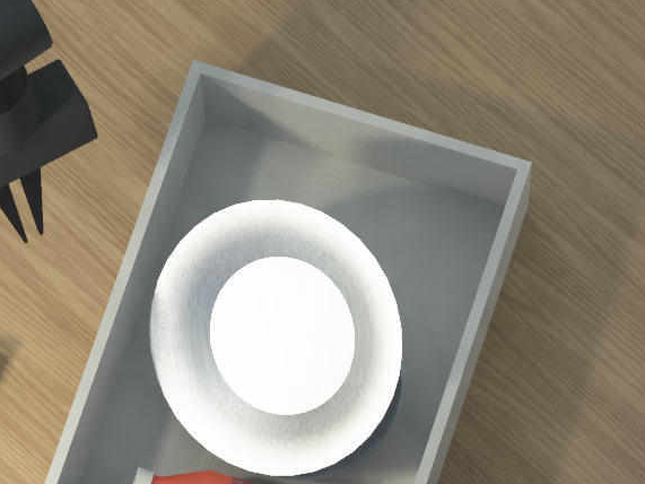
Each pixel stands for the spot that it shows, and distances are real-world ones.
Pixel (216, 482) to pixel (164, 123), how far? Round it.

I get 0.4 metres.

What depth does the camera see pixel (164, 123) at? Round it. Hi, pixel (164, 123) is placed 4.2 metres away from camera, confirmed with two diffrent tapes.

According to the information above, 4.2 metres.

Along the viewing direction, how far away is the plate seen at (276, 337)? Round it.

It's 4 metres away.

